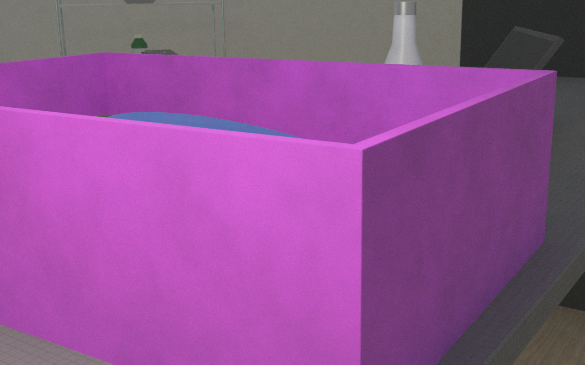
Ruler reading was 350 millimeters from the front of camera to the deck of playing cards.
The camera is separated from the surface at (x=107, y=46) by 4167 millimeters.
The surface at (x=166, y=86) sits 934 millimeters from the camera.
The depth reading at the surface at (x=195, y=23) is 3807 millimeters.
